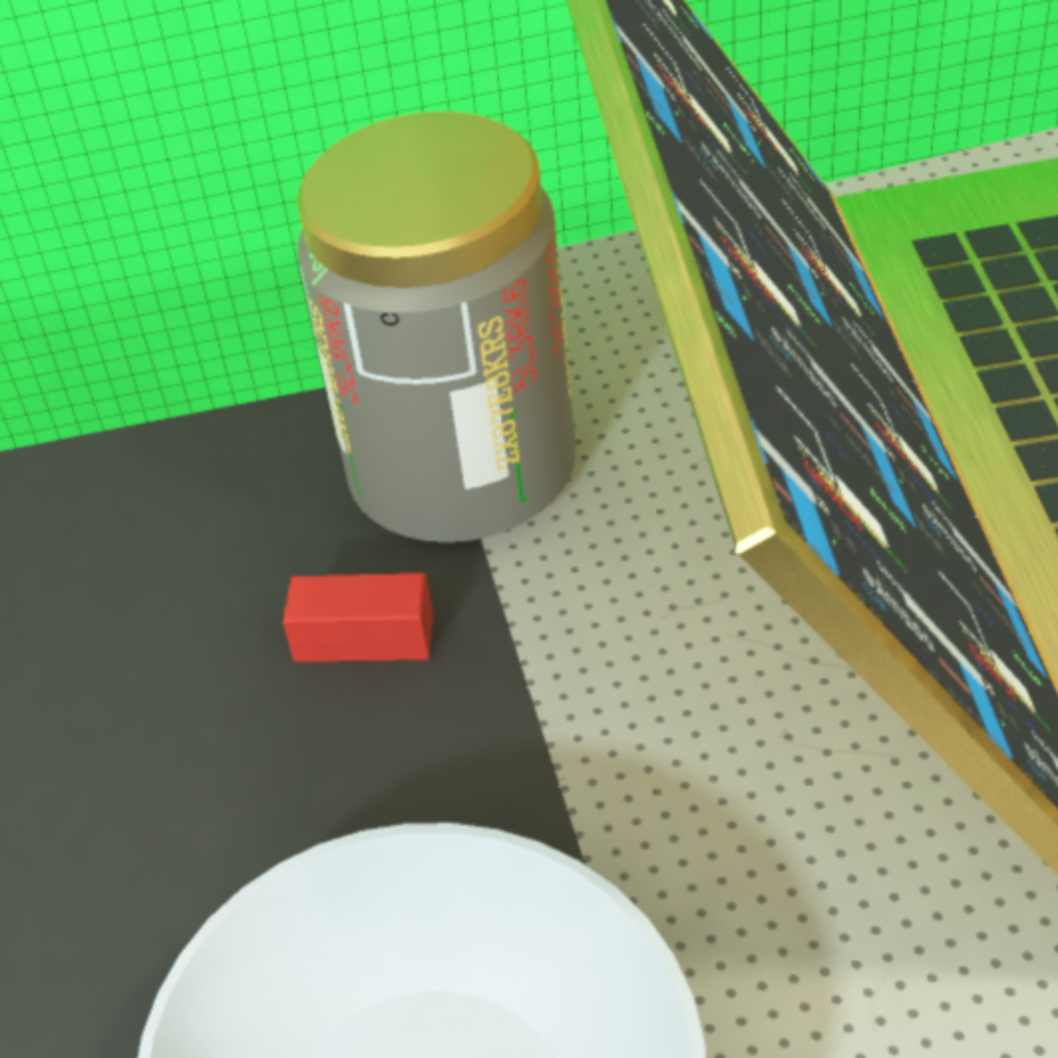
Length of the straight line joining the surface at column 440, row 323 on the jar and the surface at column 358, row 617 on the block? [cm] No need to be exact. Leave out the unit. 10
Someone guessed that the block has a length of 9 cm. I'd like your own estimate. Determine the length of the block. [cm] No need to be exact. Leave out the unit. 5
